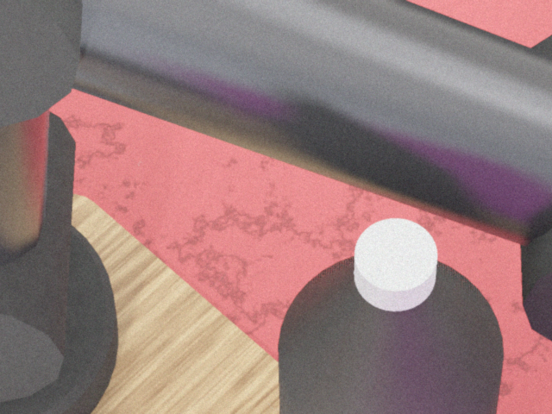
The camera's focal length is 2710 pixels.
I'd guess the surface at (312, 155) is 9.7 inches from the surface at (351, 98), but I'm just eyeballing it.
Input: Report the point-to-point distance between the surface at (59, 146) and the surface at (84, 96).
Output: 6.3 inches
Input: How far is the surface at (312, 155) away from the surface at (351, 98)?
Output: 1.2 inches
